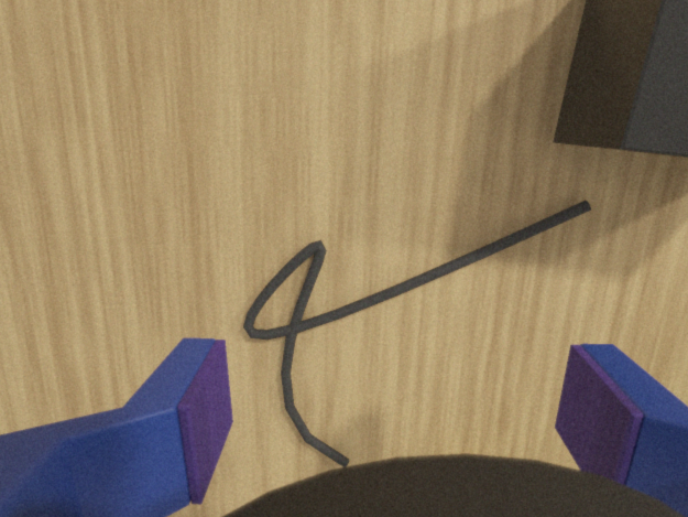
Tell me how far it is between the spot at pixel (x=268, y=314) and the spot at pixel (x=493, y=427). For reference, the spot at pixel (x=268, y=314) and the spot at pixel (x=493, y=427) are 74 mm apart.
74 mm
